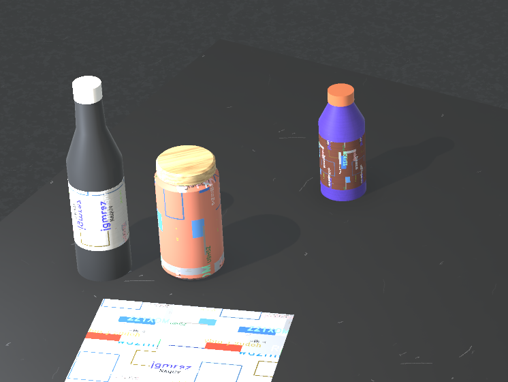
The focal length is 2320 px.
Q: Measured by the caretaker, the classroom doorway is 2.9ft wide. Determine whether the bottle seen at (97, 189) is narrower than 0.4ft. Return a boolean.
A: True
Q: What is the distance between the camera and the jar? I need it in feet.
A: Approximately 8.1ft
